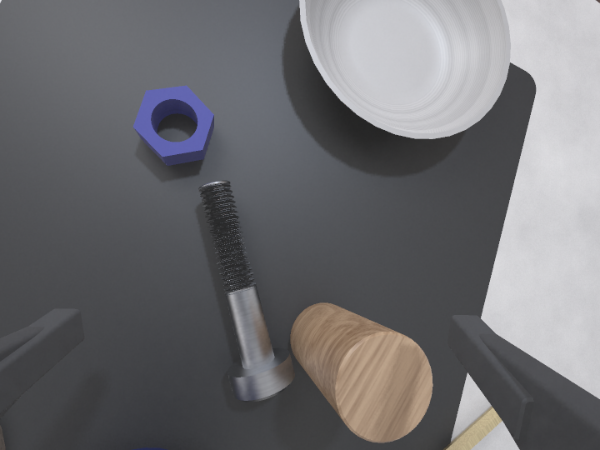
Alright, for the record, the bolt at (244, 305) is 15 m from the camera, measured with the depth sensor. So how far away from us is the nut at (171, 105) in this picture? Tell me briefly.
Its depth is about 16.6 cm.
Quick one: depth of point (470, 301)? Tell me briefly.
It's about 21 cm away.
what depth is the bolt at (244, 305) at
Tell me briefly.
About 15.4 cm, going by the photo. Is 15 m a typo?
